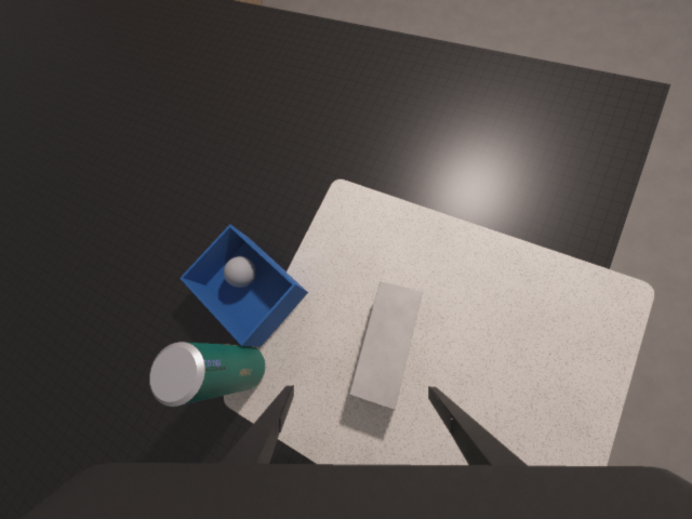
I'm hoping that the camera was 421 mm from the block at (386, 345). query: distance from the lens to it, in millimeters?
342 mm.
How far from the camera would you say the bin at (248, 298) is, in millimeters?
425 mm.
